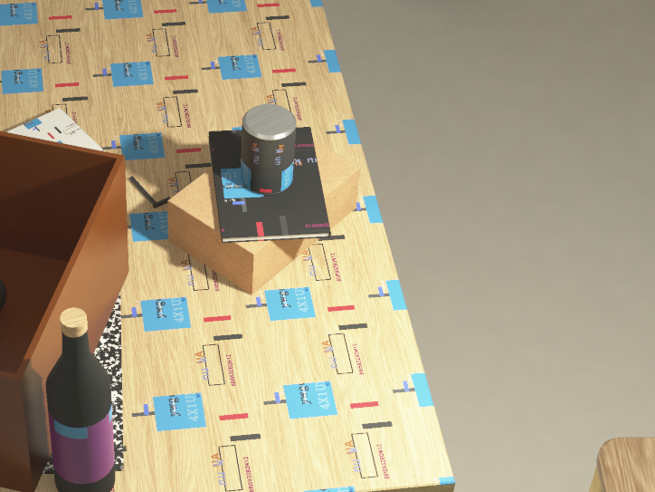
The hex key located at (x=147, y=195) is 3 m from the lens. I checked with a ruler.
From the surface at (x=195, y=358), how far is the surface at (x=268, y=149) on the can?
0.38 m
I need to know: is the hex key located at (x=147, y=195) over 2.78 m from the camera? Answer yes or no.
yes
